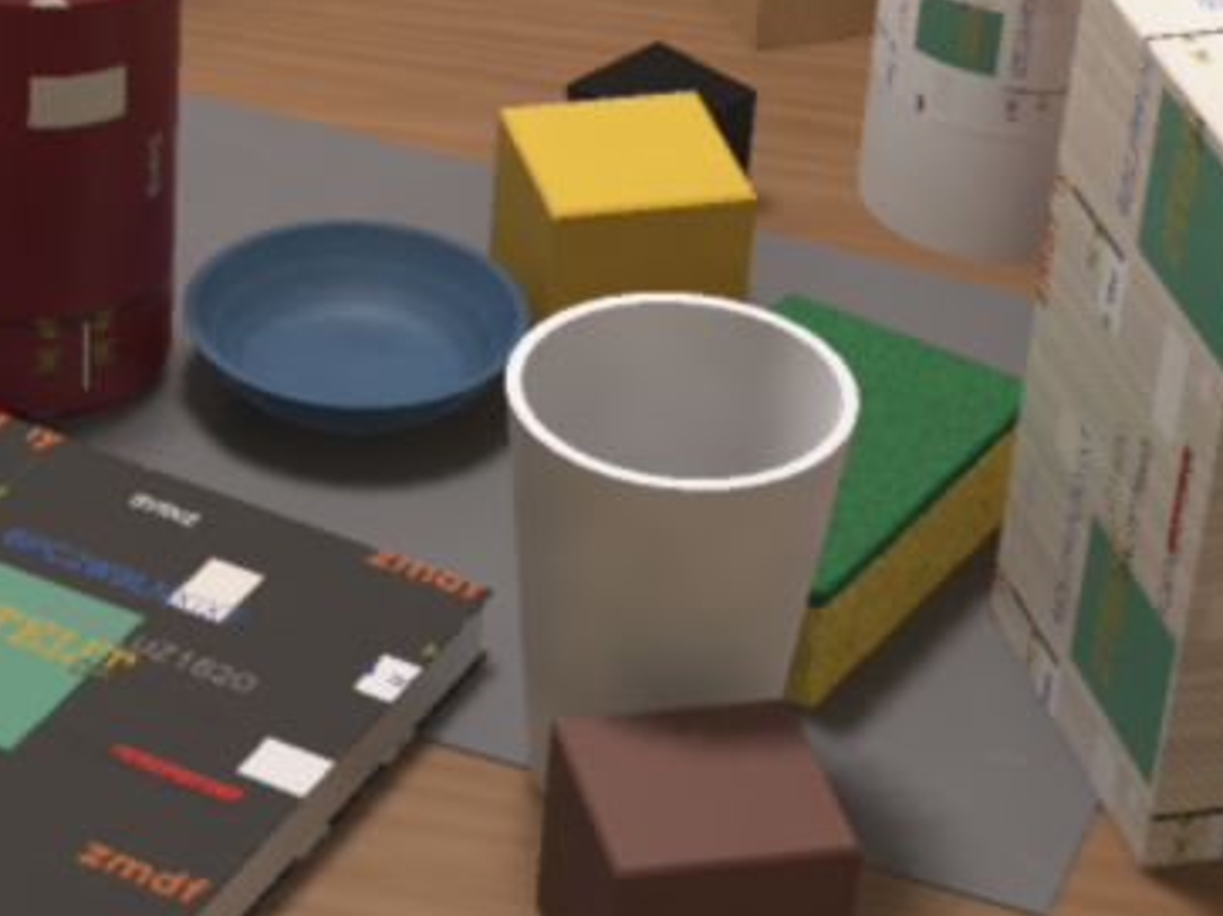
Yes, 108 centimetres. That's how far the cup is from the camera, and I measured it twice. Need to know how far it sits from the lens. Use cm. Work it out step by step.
Depth ≈ 108.0 cm, as given
So the depth is 108.0 cm.
